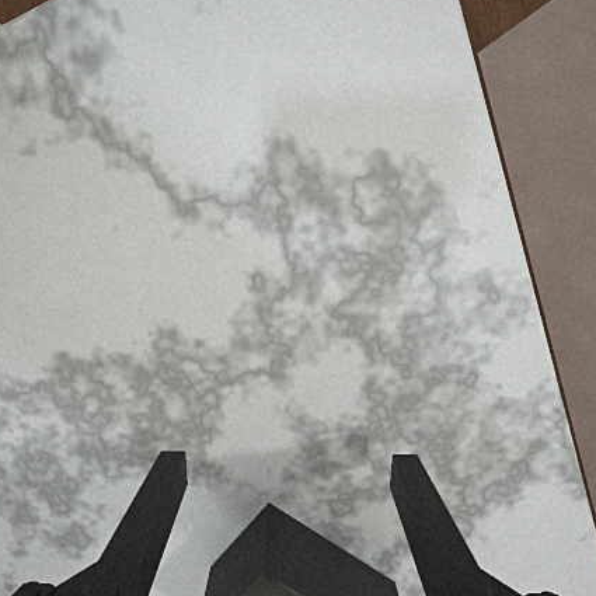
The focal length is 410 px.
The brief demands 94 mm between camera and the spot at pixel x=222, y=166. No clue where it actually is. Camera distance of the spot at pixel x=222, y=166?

The camera is 131 mm from the spot at pixel x=222, y=166.

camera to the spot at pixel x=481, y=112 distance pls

128 mm from the camera.

